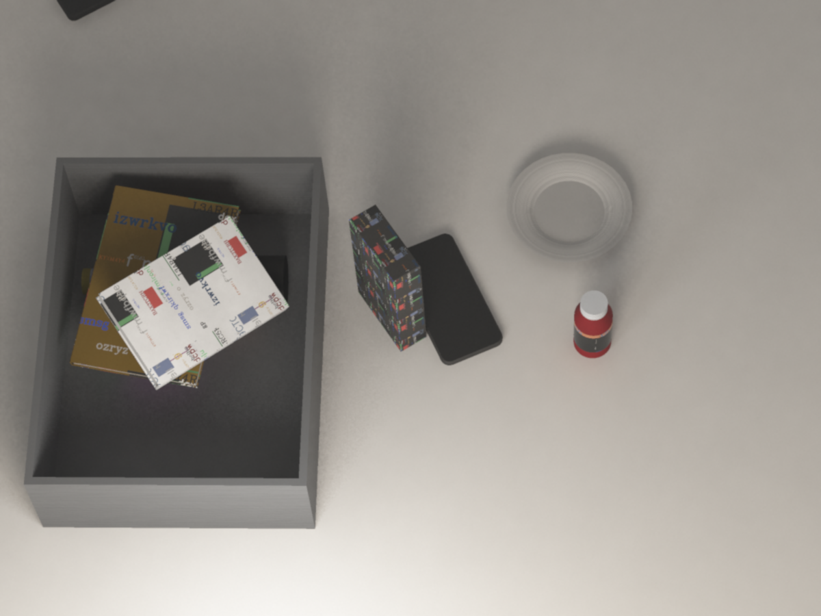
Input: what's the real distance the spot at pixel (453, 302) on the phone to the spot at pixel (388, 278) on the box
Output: About 0.17 m apart.
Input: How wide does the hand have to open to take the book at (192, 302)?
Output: 0.12 m wide.
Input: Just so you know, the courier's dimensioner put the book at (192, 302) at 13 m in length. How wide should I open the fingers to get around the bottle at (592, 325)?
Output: Close to 0.04 m.
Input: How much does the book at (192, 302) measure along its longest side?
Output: About 0.18 m, going by the photo. Is 13 m a typo?
